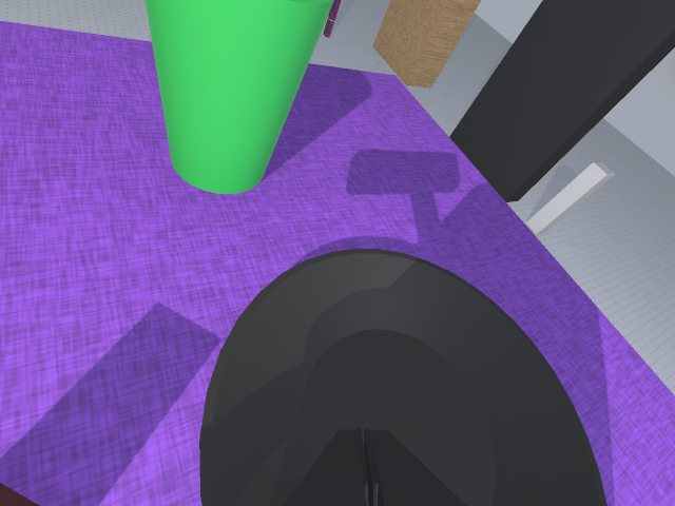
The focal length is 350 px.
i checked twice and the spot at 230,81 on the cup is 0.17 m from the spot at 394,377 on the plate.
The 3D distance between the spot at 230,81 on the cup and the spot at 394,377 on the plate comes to 0.17 m.
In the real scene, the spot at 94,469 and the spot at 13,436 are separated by 0.03 m, point to point.
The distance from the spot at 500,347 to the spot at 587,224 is 2.91 m.
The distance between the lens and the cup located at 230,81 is 0.17 m.
